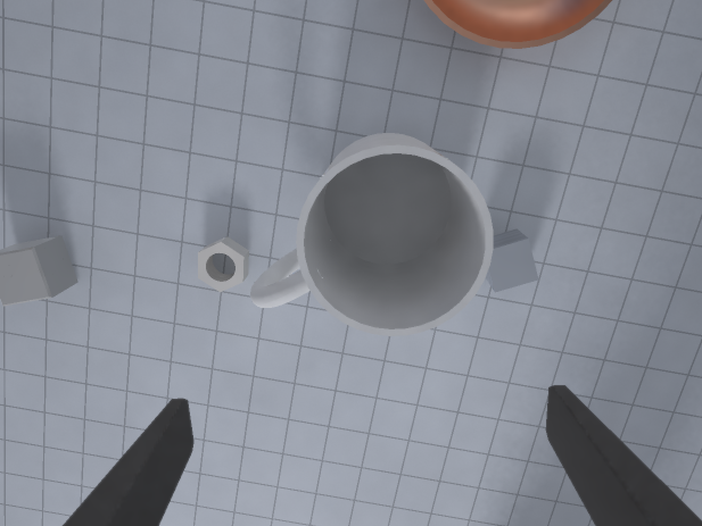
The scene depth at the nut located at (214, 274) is 31.1 cm.
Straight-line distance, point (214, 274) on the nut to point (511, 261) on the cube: 16.5 cm.
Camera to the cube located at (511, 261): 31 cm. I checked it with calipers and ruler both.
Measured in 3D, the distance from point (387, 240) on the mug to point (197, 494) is 23.4 cm.
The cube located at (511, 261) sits 31 cm from the camera.
